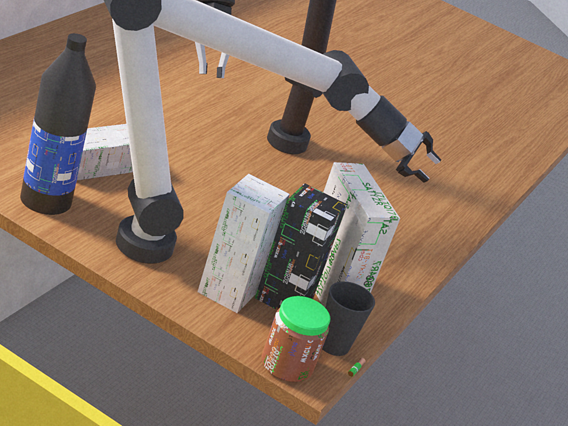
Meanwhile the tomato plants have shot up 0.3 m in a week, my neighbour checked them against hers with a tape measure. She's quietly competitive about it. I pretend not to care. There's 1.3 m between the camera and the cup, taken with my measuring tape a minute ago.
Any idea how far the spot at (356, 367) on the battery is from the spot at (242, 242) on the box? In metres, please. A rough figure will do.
0.2 m.
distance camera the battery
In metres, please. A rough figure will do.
1.3 m.
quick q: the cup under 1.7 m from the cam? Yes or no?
Yes.
